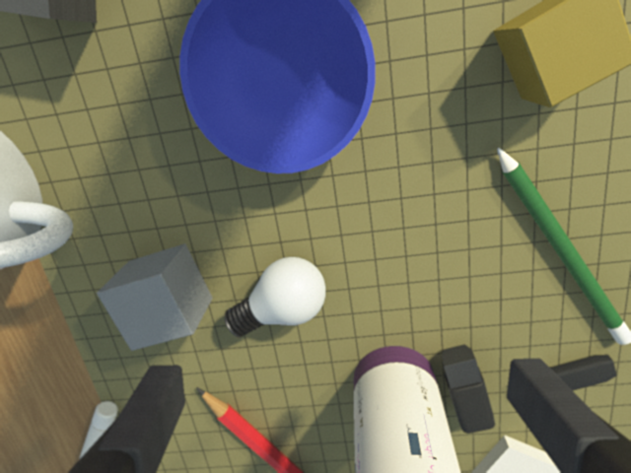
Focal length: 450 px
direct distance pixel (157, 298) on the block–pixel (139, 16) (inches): 5
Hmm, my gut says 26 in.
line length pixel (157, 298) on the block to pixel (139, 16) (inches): 5
